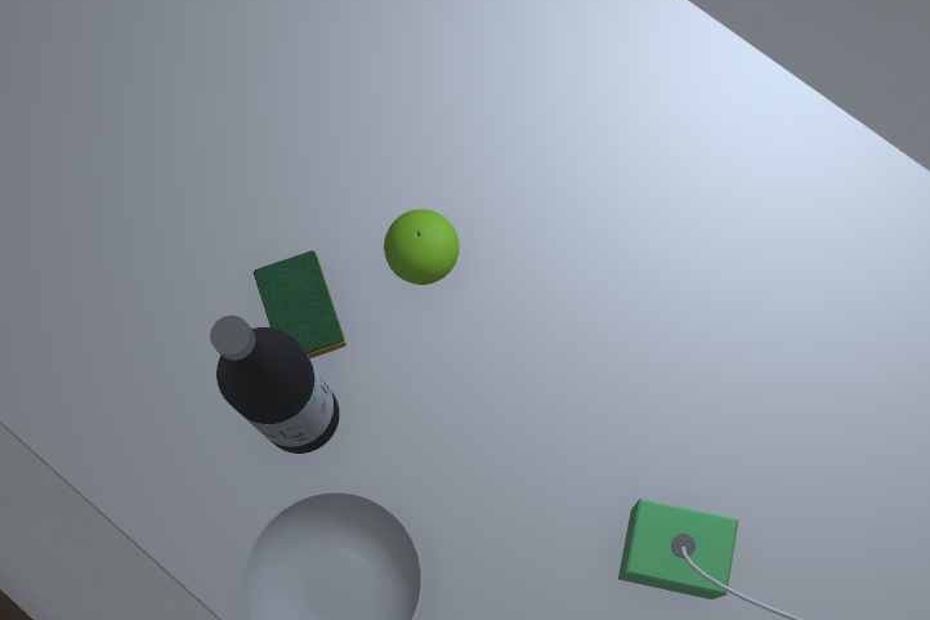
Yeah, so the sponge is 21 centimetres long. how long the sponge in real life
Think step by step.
Actual size ≈ 21.0 cm, as given
No estimate is needed, so the answer is 21.0 cm.
